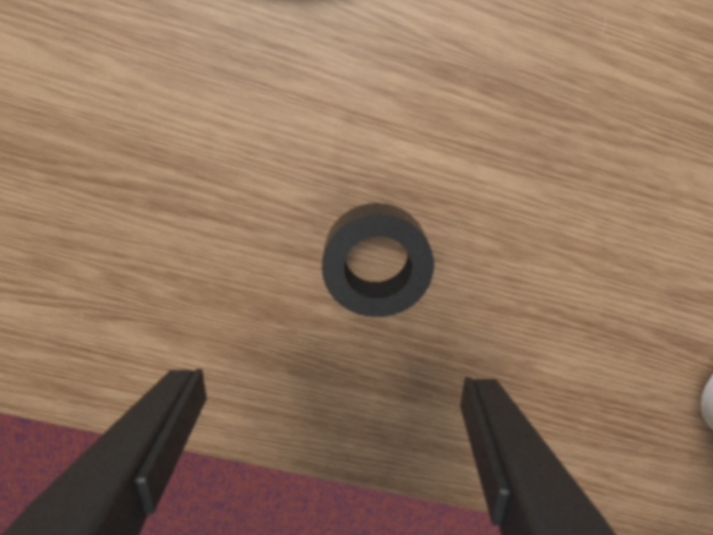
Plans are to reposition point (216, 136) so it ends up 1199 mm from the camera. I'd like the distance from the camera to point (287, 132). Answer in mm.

198 mm

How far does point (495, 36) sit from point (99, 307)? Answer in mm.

235 mm

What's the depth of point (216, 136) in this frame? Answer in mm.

199 mm

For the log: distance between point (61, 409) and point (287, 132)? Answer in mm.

217 mm

